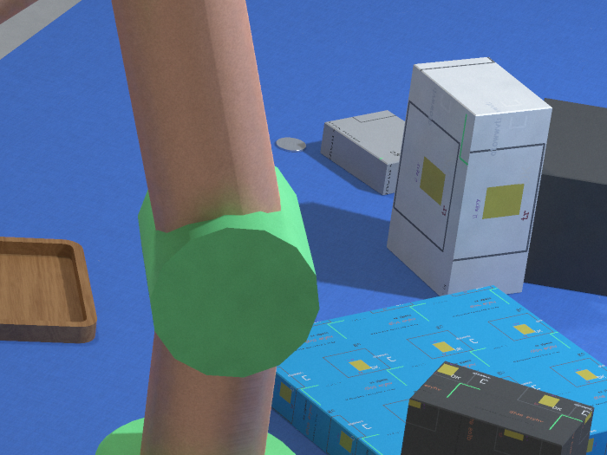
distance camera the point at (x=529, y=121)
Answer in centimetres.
269
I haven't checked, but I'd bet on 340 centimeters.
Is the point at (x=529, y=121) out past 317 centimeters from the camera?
no
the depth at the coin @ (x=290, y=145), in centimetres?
295
